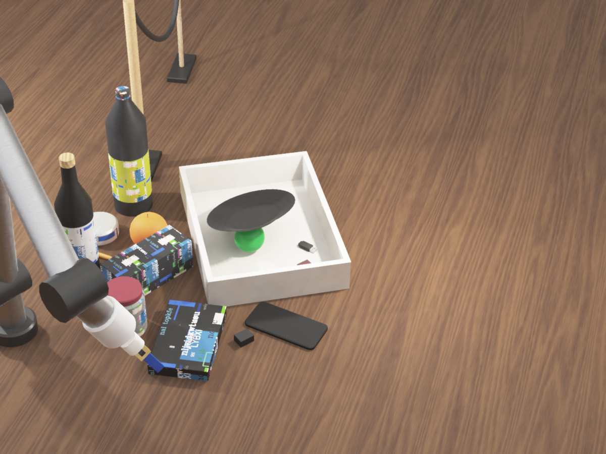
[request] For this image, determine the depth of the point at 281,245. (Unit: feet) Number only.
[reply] 8.2
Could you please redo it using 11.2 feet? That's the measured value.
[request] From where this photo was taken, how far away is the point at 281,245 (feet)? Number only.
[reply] 11.2
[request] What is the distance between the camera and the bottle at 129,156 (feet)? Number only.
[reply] 11
